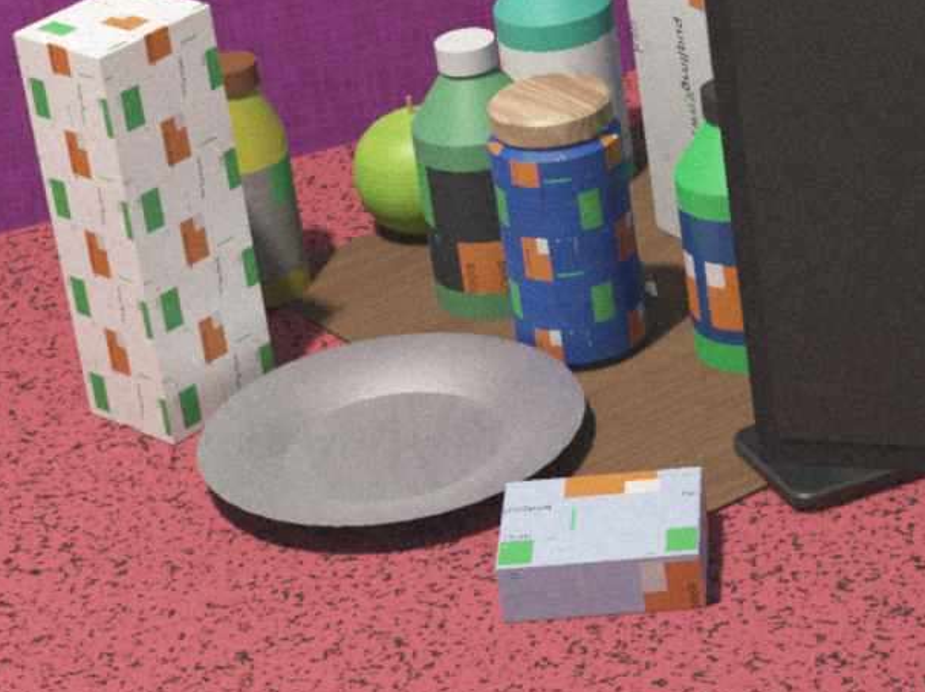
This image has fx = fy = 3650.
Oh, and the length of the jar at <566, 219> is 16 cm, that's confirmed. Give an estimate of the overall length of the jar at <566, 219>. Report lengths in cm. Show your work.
Physical size = 16.0 cm, as given
Answer: 16.0 cm
